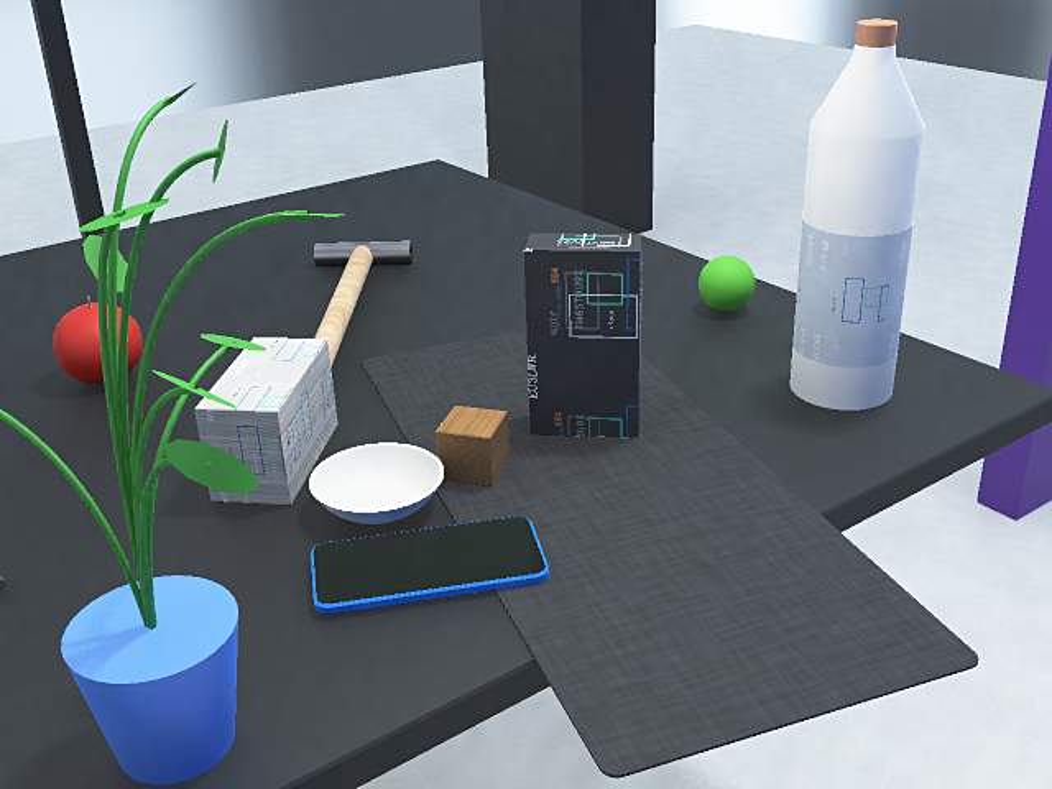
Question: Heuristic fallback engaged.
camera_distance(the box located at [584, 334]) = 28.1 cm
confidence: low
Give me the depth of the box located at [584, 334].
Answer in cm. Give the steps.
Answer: Physical size ≈ 8.8 cm
Endpoints: (528, 336), (640, 336)
Apparent size = 640 − 528 = 112 px
Focal length ≈ 1160 px
Distance = focal length × physical size ÷ apparent size = 1160 × 8.8 ÷ 112 = 91.1 cm
